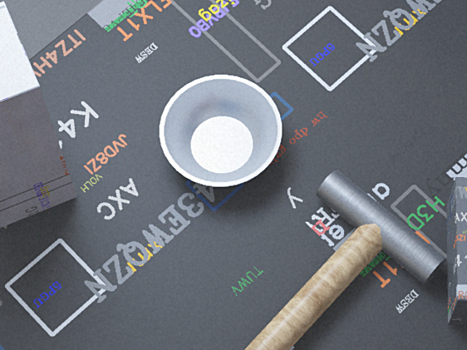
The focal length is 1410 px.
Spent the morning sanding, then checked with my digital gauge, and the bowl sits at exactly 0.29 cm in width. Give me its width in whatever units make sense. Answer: 0.29 cm can't be right. It looks like about 9.5 cm.
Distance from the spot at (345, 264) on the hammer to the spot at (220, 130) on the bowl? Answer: About 15.7 cm.
